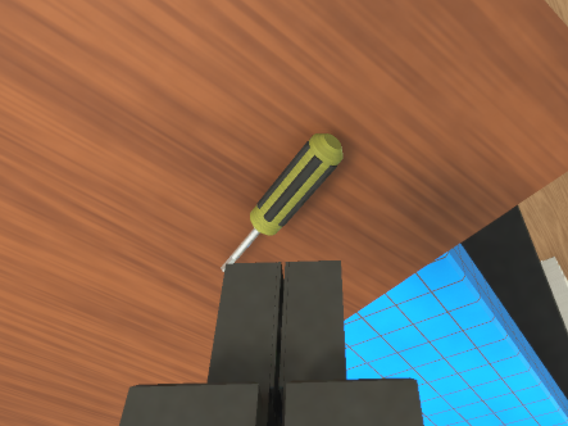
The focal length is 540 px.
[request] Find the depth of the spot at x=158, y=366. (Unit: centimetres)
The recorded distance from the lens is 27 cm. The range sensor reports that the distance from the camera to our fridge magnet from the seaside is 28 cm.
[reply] 27 cm
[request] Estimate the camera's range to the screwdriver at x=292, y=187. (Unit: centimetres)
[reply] 17 cm
